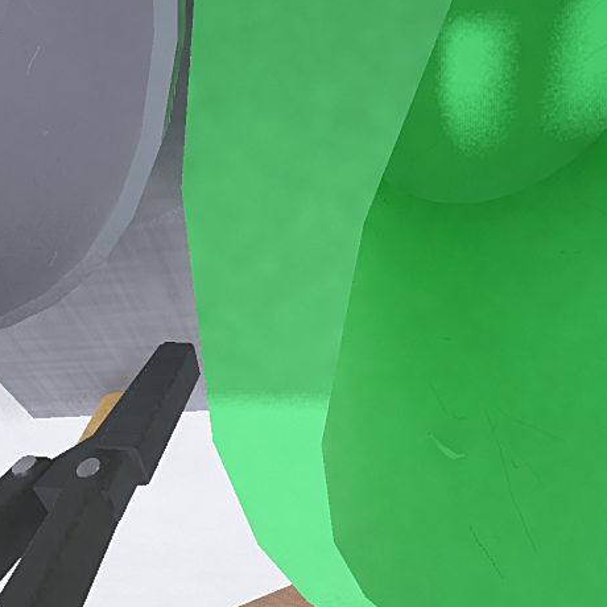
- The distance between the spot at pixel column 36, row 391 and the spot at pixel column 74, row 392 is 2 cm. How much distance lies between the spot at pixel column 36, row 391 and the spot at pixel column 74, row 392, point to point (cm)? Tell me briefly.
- According to the information above, 2 cm.
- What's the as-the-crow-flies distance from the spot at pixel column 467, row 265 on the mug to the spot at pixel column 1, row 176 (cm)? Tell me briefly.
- I get 13 cm.
